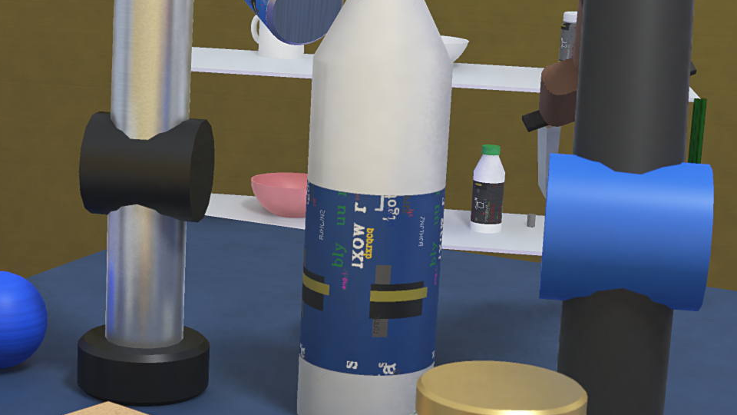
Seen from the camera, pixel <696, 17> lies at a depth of 371.2 cm.
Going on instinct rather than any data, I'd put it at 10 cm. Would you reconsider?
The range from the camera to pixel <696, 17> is 371.2 cm.
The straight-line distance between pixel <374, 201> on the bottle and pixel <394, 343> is 9.2 cm.
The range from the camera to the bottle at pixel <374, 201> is 99.9 cm.
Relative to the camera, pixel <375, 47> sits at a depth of 98.7 cm.
